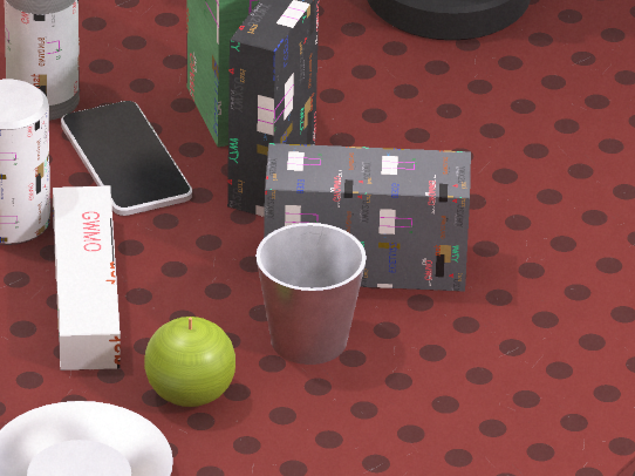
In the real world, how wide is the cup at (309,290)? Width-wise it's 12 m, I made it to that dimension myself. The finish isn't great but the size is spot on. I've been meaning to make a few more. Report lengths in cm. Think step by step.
12 m can't be right, so I'll go by the picture.
Depth ≈ 344.2 cm
Opposite edges: (263, 293), (357, 293)
Span in pixels = 357 - 263 = 94 px
Focal length ≈ 4490 px
Real span = depth × span in pixels / focal length = 344.2 × 94 / 4490 = 7.2 cm
